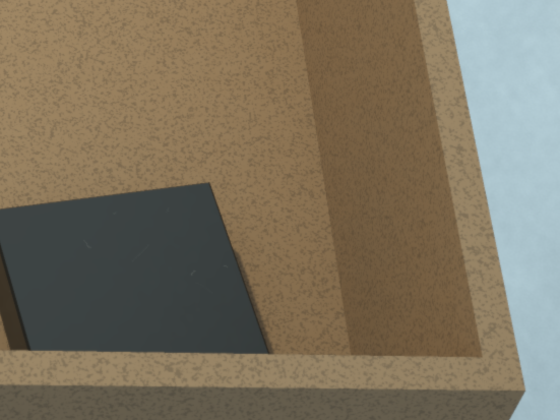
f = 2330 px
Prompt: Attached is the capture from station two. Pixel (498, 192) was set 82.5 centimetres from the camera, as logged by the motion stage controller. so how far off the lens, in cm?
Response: 82.5 centimetres

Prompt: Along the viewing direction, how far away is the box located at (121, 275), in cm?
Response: 74 centimetres

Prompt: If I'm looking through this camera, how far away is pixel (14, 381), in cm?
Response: 59.9 centimetres

